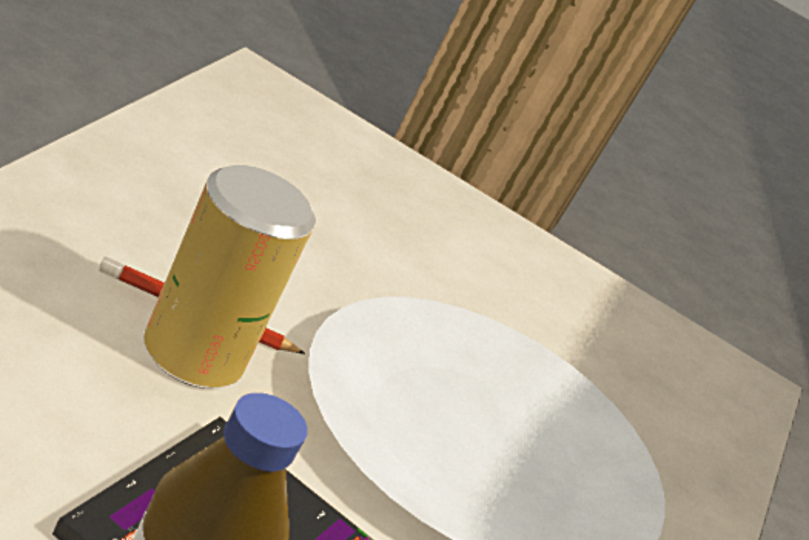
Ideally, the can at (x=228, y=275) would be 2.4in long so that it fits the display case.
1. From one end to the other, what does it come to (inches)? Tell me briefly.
Along its longest axis, the can at (x=228, y=275) measures 5.2in.
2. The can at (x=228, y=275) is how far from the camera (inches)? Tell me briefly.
The camera is separated from the can at (x=228, y=275) by 29.4in.
